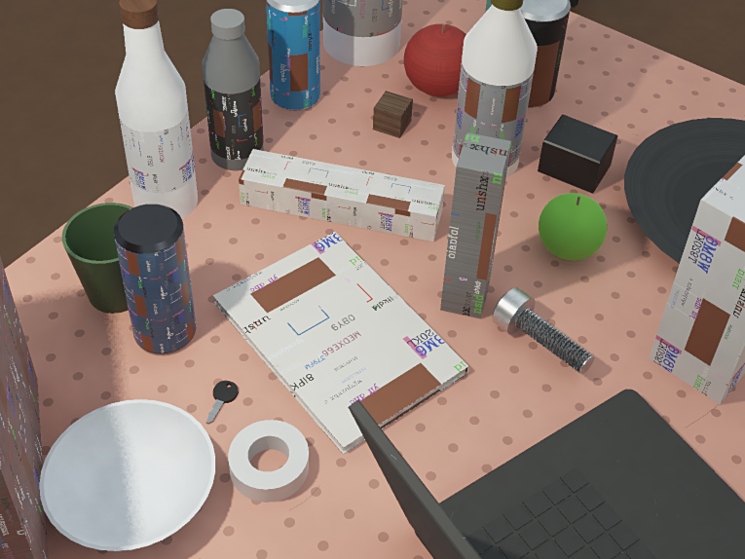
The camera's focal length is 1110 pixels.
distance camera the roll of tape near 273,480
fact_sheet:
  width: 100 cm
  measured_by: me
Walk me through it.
100 cm can't be right, so I'll go by the picture.
True span ≈ 6.0 cm
Edge pixels: (229, 461), (308, 461)
Span in the image = 308 − 229 = 79 px
Distance = focal length × true span ÷ span in the image = 1110 × 6.0 ÷ 79 = 84.3 cm
